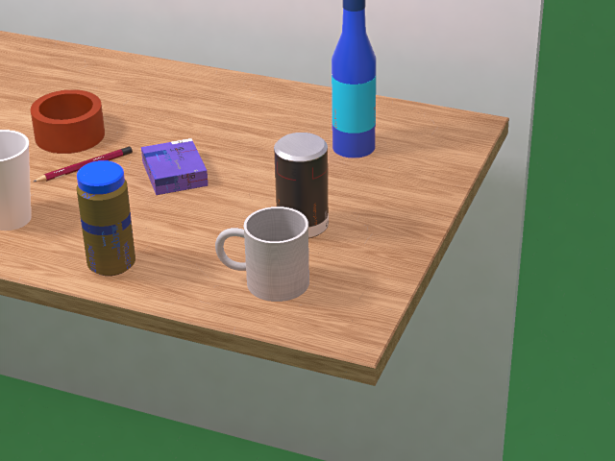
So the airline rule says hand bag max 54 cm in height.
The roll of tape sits 183 cm from the camera.
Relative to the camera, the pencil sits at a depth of 181 cm.
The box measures 8 cm across.
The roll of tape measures 10 cm across.
